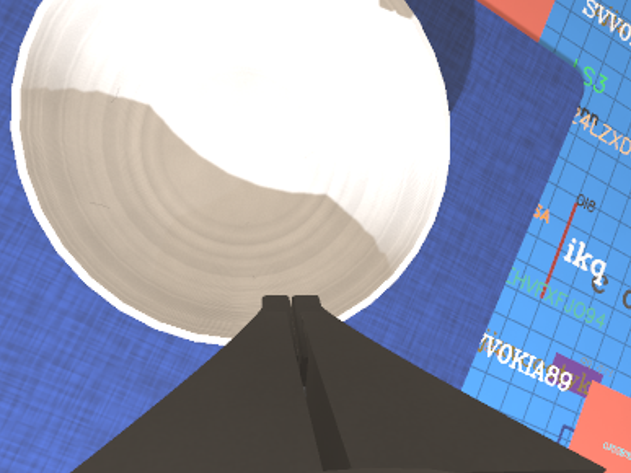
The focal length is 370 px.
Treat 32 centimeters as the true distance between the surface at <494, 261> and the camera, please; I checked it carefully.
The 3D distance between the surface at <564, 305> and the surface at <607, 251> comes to 6.3 centimeters.
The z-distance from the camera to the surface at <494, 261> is 32 centimeters.
